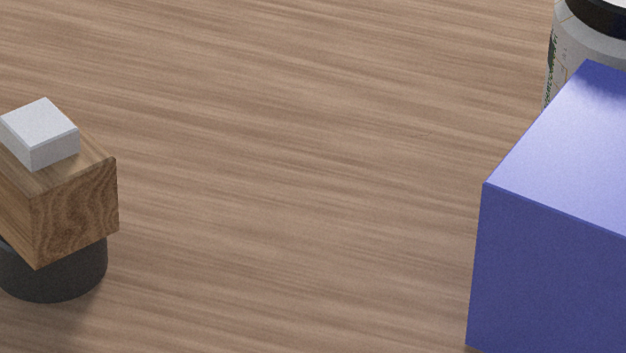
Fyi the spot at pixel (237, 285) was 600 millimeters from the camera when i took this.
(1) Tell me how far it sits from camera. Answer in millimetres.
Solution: 600 millimeters.
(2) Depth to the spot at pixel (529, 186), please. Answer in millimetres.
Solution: 543 millimeters.
